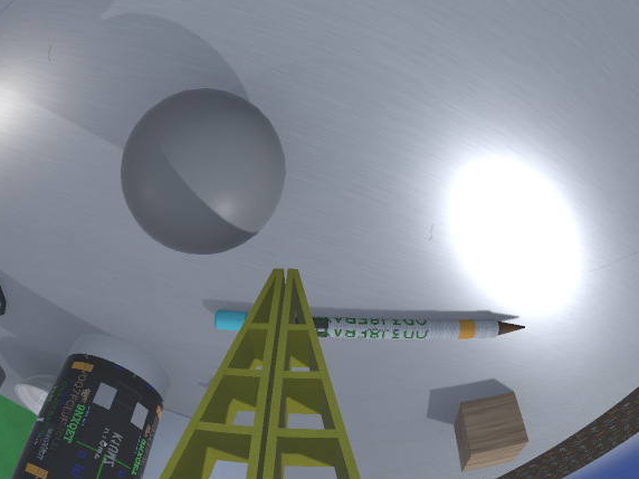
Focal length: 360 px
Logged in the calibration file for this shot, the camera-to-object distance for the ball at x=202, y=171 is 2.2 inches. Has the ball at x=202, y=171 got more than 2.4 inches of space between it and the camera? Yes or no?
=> No
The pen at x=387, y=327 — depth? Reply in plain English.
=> It's 4.7 inches away.
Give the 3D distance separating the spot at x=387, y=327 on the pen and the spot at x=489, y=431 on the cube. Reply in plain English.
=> I get 3.6 inches.
